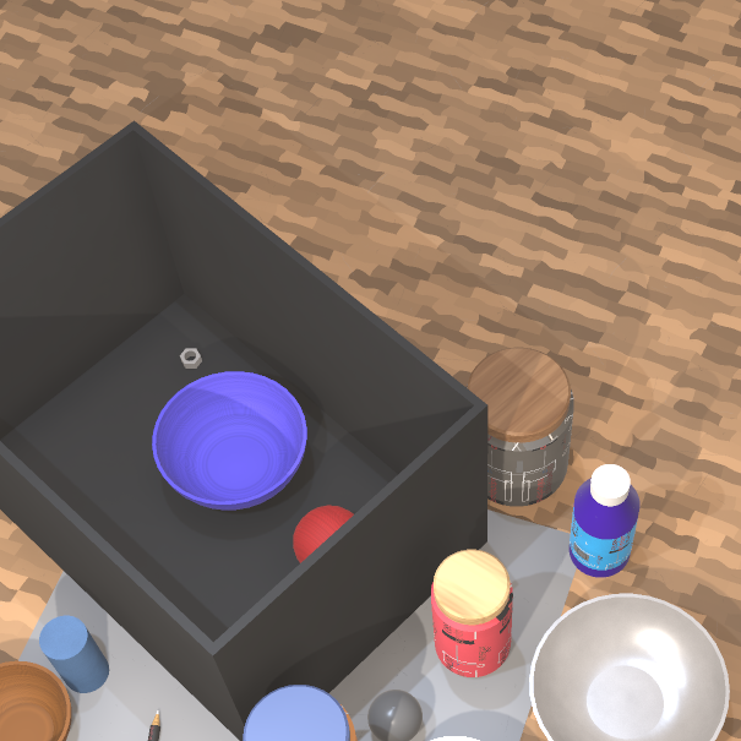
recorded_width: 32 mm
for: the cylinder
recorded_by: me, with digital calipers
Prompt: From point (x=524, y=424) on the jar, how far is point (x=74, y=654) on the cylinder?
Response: approx. 361 mm

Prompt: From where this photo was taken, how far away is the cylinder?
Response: approx. 1034 mm

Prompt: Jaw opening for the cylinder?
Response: 32 mm

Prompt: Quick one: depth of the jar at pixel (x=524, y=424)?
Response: approx. 1071 mm

